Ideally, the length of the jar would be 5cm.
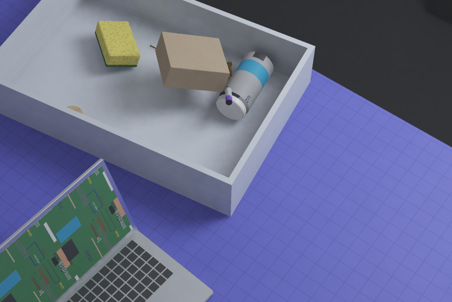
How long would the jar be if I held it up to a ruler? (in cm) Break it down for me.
Distance ≈ 189.9 cm
Opposite edges: (225, 115), (265, 55)
Span in the image = √((265 - 225)² + (115 - 55)²) = 72 px
Focal length ≈ 870 px
True span = distance · span in the image / focal length = 189.9 · 72 / 870 = 15.7 cm
